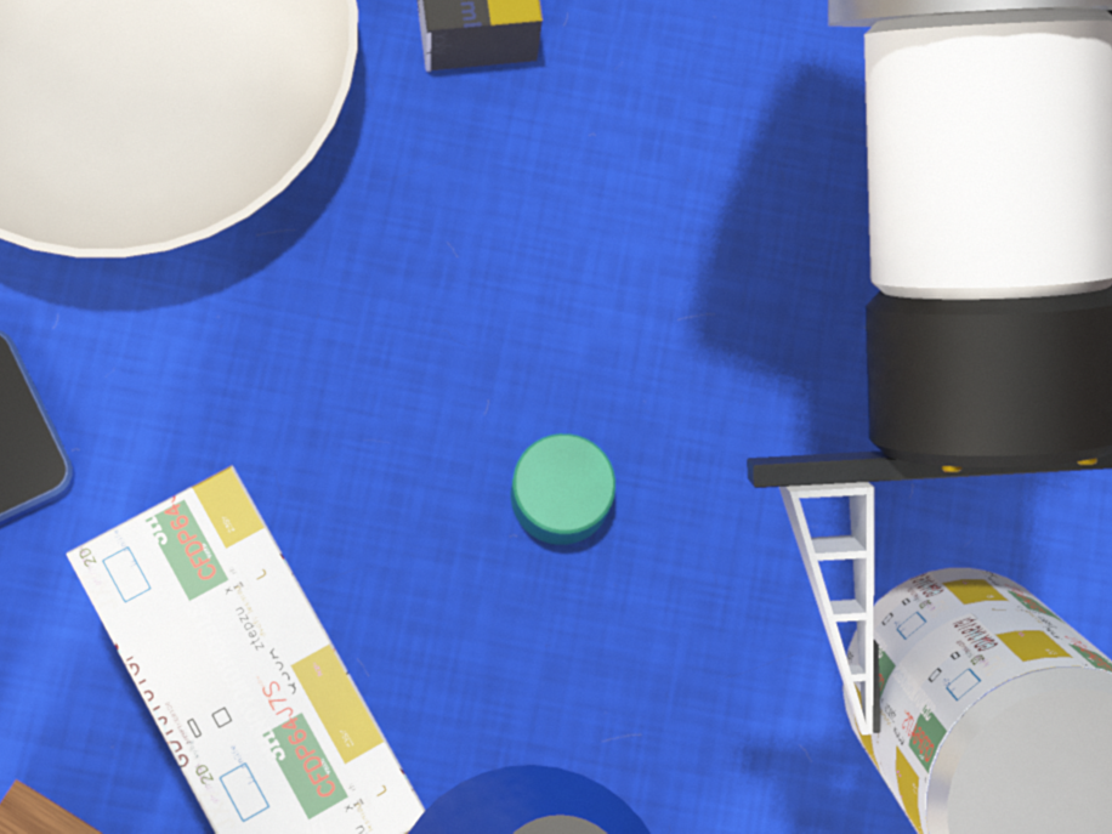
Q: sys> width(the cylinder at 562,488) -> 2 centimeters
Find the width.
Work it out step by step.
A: Real span ≈ 2.0 cm (your figure)
There's nothing to calculate: the width is 2.0 cm.
